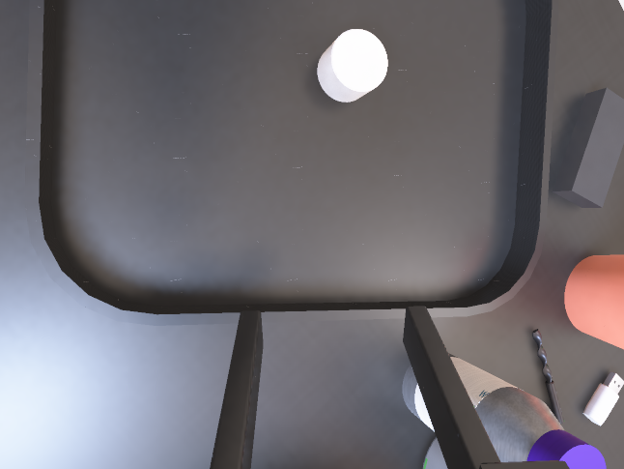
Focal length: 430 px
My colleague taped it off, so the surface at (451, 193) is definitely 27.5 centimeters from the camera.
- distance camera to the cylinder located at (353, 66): 22.5 centimeters
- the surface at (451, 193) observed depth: 27.5 centimeters
